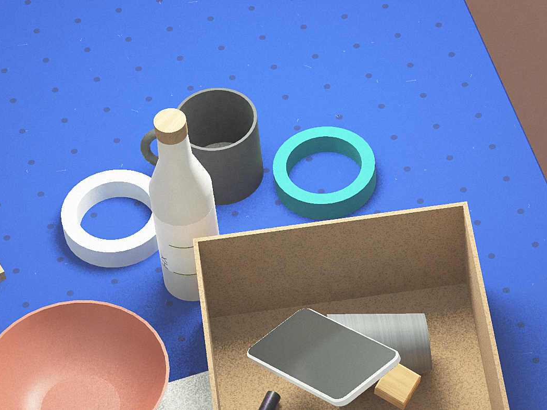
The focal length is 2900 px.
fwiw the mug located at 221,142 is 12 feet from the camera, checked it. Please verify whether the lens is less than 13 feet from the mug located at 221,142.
yes
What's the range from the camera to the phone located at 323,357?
11 feet
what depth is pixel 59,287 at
12 feet
